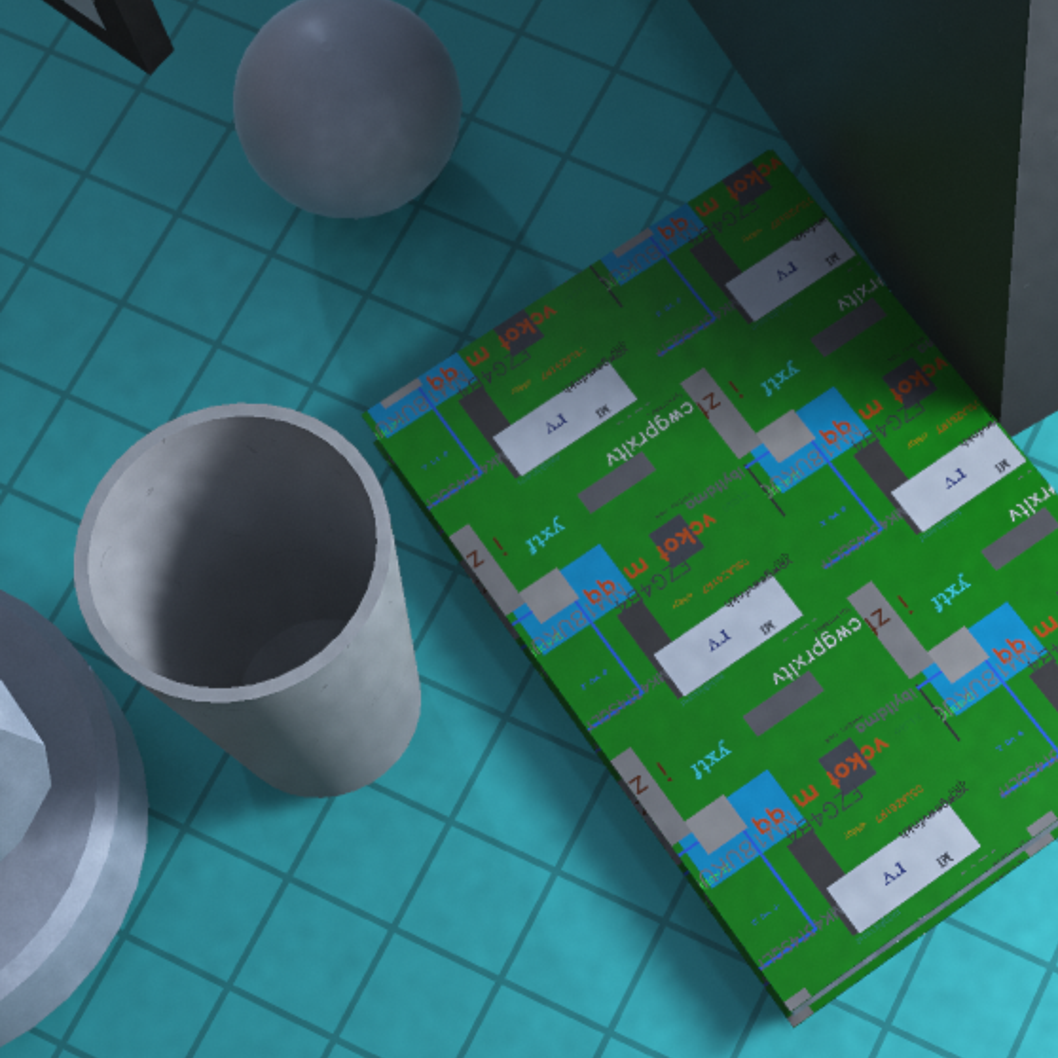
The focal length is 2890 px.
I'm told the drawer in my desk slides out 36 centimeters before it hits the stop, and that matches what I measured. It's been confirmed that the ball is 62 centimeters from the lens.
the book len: 16 centimeters
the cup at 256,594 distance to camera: 60 centimeters
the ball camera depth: 62 centimeters
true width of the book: 11 centimeters
